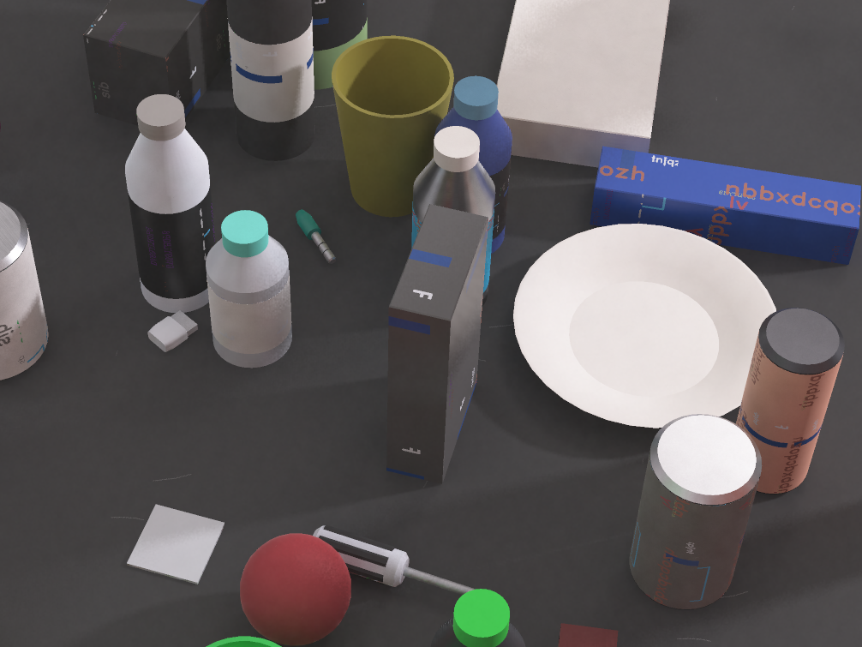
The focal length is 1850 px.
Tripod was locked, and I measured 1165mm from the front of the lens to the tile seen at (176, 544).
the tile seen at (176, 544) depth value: 1165mm
